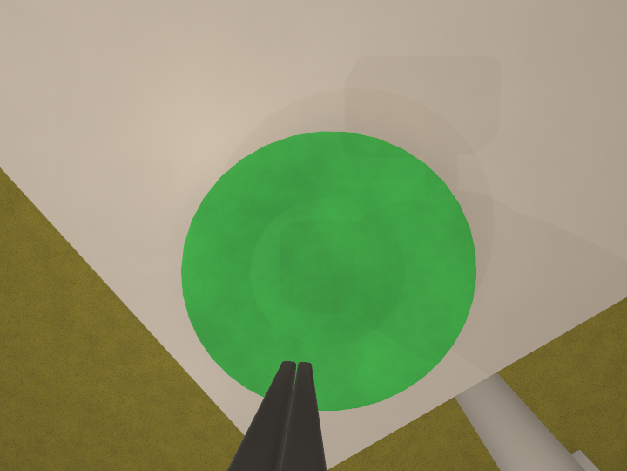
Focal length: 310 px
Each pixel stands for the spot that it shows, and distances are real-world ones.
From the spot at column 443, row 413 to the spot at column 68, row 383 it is 139.7 centimetres.
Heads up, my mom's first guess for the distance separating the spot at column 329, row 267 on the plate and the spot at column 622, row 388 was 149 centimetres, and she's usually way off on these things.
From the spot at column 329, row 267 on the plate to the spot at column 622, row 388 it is 154.8 centimetres.
